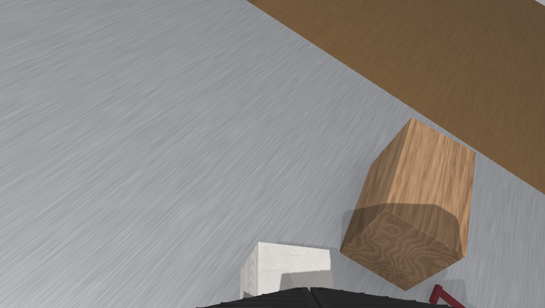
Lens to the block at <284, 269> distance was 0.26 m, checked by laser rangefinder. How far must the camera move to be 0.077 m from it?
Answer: 0.183 m
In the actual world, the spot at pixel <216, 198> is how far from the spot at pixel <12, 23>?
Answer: 0.286 m
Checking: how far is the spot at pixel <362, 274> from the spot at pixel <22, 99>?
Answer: 0.344 m
